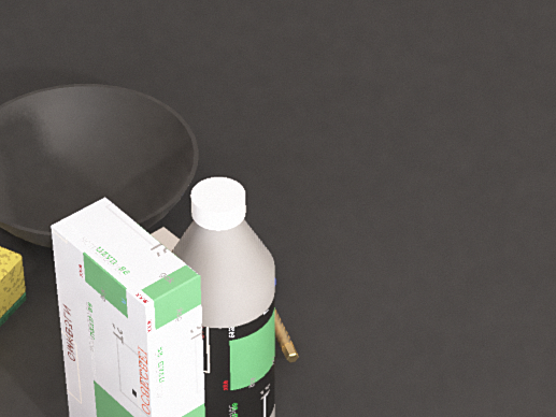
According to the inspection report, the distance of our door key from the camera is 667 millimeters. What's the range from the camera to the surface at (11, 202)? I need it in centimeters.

141.8

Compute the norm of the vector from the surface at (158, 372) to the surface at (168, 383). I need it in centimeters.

1.4

